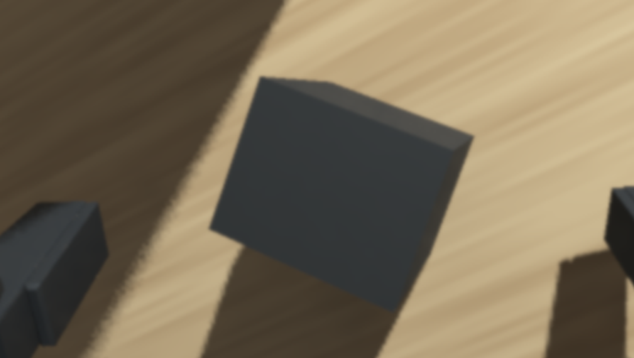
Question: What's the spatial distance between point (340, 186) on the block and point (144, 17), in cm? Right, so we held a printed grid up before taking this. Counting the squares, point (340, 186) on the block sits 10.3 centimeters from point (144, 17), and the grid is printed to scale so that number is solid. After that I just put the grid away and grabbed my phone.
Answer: 10.3 centimeters.

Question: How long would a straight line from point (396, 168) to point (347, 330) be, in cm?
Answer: 7.7 centimeters.

